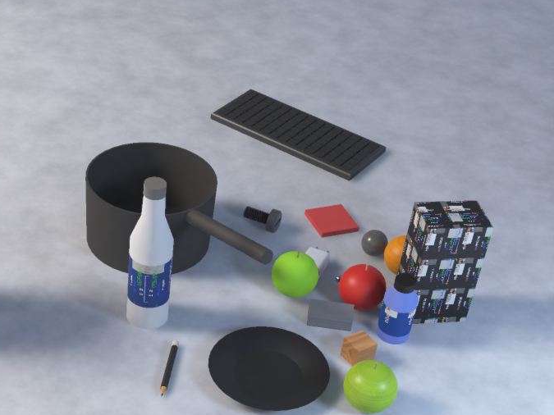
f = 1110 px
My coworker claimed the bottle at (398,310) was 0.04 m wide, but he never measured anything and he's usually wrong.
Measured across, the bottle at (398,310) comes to 0.05 m.
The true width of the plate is 0.17 m.
